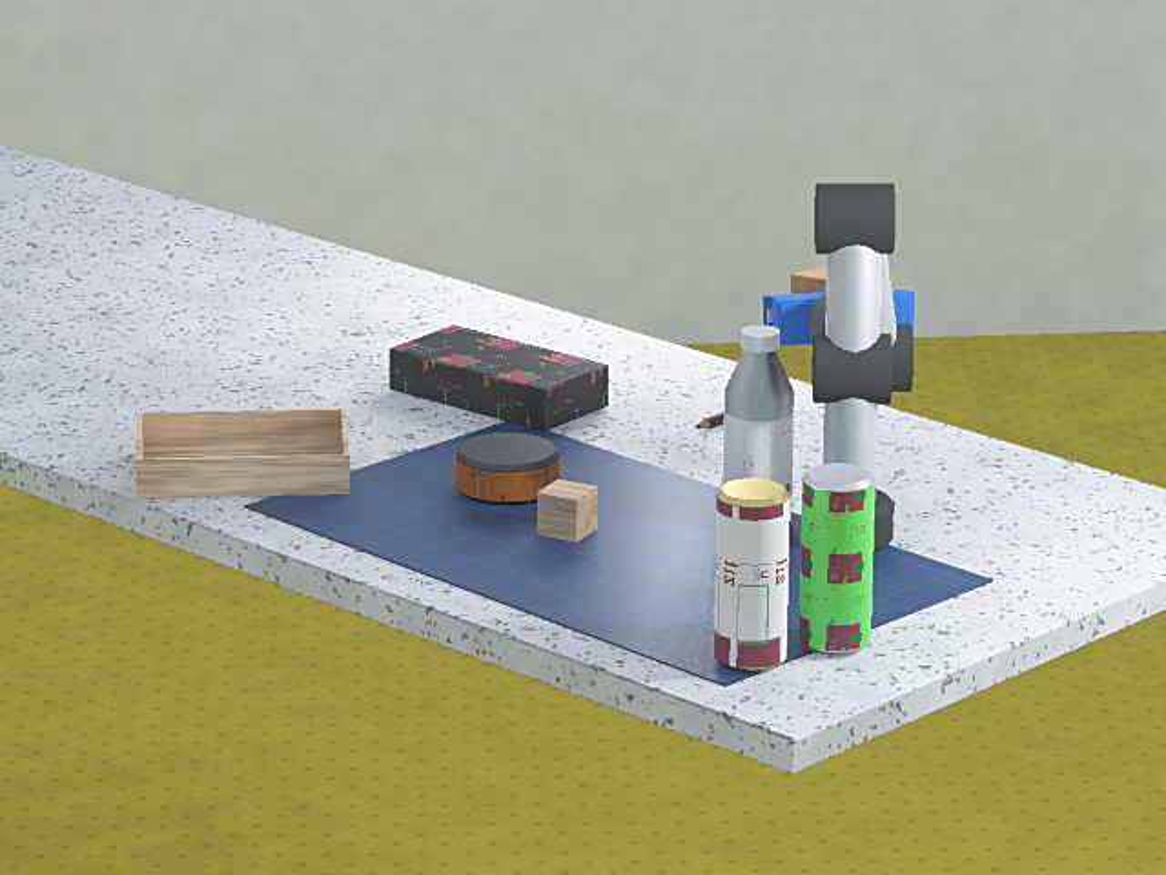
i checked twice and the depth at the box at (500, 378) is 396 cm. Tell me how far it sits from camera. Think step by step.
Distance from the camera ≈ 396.0 cm (given)
No estimate is needed, so the answer is 396.0 cm.
